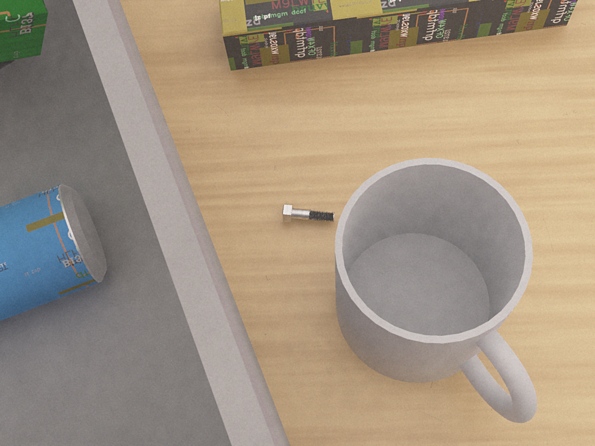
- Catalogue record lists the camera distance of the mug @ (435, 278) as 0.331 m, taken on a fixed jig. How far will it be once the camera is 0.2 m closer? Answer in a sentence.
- That comes to 0.131 m.
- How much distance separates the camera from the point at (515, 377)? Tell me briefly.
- Depth: 0.259 m.
